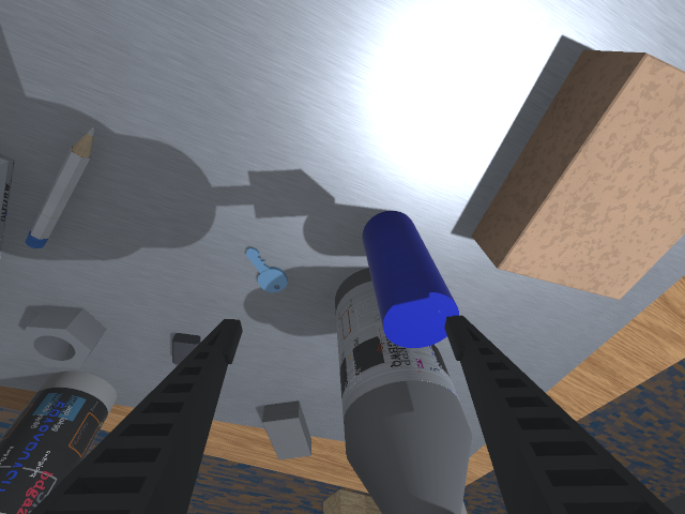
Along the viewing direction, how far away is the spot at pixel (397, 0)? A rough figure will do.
about 15 centimeters
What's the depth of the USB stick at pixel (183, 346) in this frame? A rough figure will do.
about 25 centimeters
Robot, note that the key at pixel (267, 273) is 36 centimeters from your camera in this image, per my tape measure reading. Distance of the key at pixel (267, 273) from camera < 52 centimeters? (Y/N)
Y
